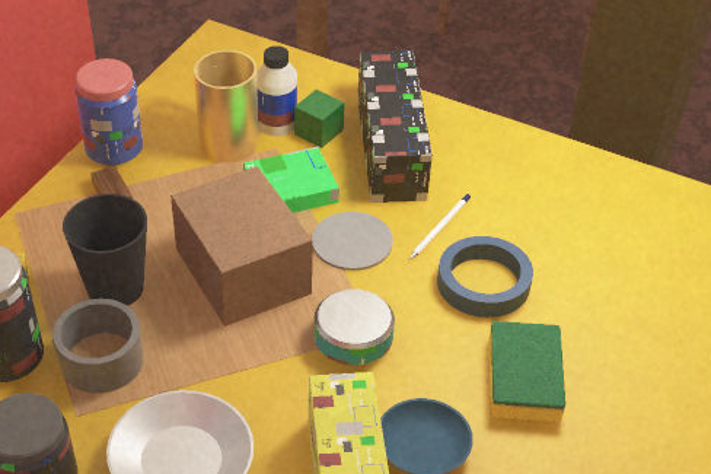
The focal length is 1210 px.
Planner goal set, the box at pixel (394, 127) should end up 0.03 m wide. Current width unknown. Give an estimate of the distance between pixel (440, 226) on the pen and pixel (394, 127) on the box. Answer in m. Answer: 0.13 m
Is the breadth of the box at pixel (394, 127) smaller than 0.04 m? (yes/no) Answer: No
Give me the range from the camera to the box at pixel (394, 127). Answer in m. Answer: 1.42 m
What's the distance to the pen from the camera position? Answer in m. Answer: 1.4 m
